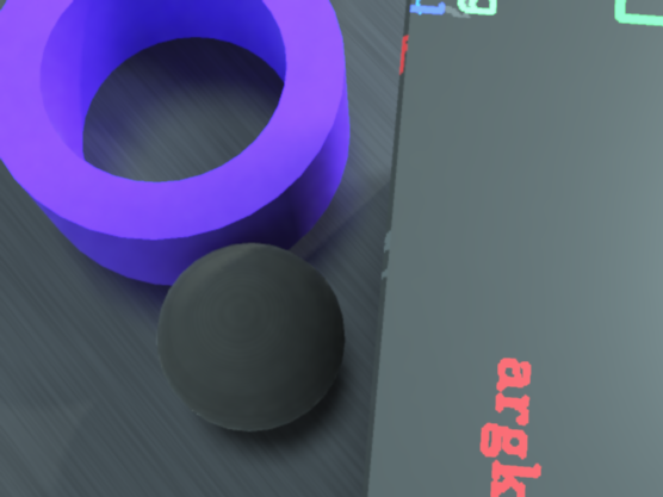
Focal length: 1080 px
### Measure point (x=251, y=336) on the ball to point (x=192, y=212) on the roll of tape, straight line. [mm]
Approximately 45 mm.

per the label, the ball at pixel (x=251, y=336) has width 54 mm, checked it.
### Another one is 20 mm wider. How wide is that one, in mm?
74 mm.

